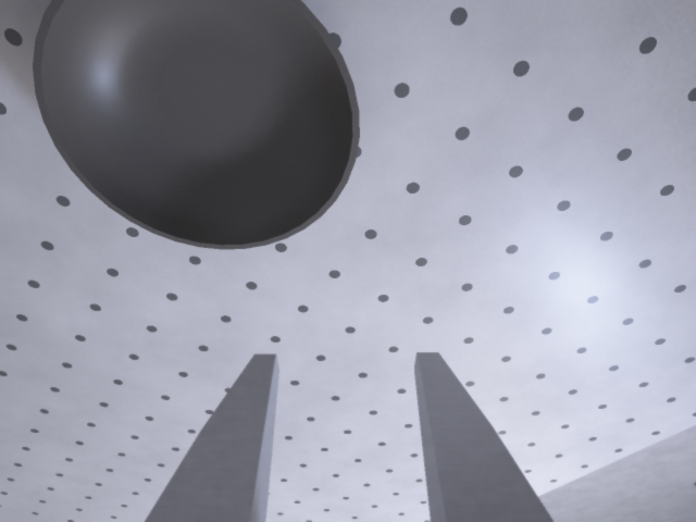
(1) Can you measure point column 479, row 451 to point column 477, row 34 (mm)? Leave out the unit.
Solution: 170
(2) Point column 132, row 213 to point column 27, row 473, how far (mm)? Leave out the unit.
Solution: 396
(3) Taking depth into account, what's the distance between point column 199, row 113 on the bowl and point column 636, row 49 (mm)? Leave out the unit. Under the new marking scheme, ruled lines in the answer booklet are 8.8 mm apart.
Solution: 197
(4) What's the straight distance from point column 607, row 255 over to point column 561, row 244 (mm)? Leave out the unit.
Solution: 31
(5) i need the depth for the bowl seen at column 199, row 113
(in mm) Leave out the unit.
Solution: 223
